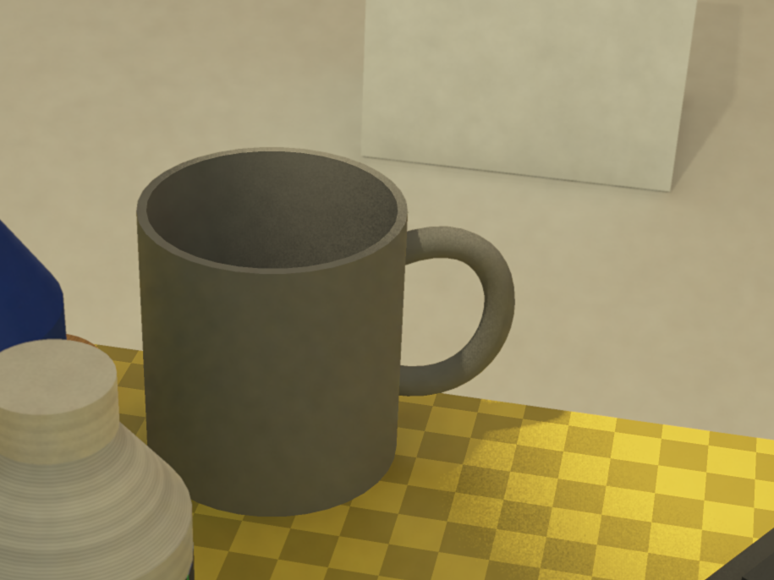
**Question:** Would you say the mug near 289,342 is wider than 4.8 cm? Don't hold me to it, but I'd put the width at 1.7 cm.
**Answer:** yes

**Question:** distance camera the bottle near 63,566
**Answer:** The depth is 37.3 cm.

